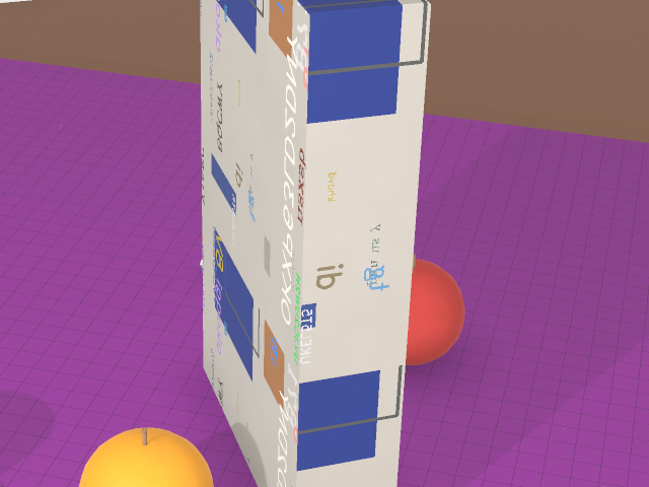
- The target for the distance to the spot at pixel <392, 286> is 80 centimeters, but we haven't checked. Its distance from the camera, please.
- 74.3 centimeters
